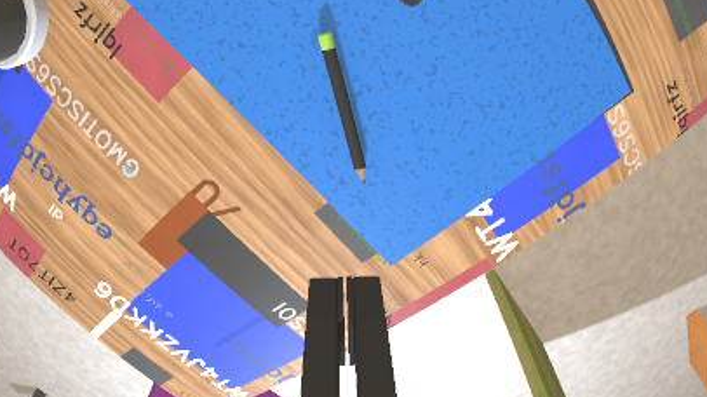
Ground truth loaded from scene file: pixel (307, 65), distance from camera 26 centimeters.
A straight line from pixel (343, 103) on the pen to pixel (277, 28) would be 7 centimeters long.
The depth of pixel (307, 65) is 26 centimeters.
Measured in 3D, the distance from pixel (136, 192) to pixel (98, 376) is 196 centimeters.
